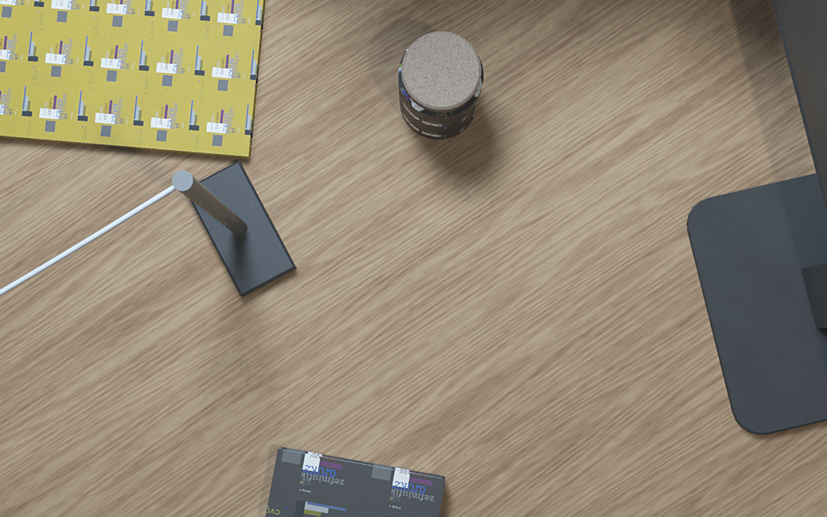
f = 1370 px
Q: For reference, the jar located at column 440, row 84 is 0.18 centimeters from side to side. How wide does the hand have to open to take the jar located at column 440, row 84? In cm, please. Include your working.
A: 0.18 centimeters can't be right, so I'll go by the picture.
Distance ≈ 113.2 cm
Endpoints: (398, 85), (482, 85)
Apparent size = 482 - 398 = 84 px
True size = distance * apparent size / focal length = 113.2 * 84 / 1370 = 6.9 cm
